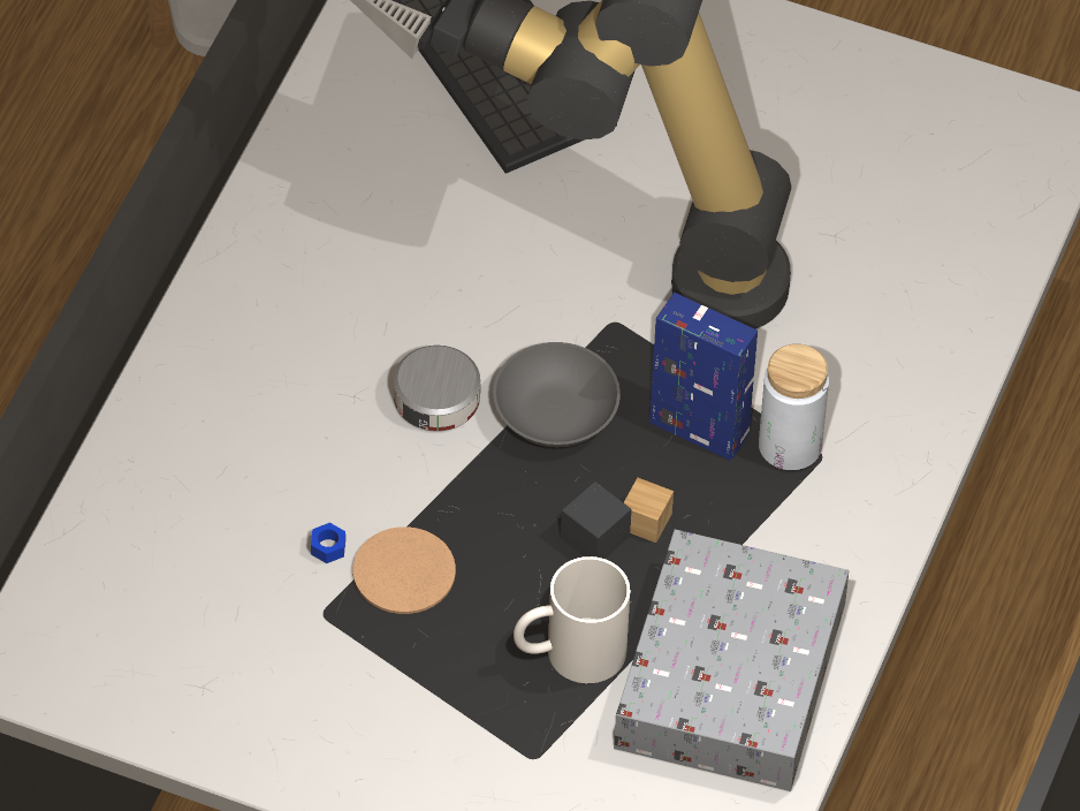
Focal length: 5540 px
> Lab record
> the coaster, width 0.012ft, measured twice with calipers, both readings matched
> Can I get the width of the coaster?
Roughly 0.3ft. The 0.012ft figure must have the wrong number or unit.
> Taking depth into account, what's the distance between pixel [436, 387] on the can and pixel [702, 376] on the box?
Around 0.9ft.
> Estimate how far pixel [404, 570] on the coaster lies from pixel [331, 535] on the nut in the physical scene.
Around 0.3ft.
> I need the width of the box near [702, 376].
Around 0.3ft.
